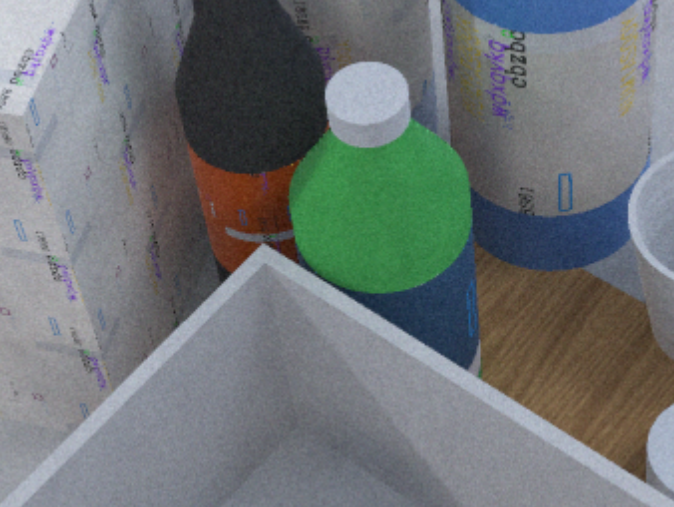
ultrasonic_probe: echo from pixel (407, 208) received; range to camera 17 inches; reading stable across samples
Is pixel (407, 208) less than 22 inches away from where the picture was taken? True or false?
true
